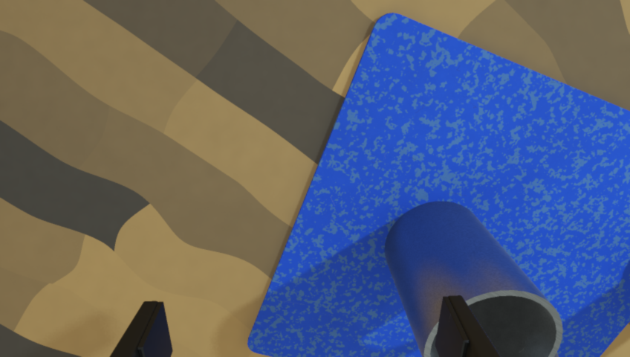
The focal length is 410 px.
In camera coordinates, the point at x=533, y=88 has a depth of 0.228 metres.
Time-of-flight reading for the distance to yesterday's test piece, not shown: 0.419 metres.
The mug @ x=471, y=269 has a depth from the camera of 0.191 metres.
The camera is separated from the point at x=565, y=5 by 0.214 metres.
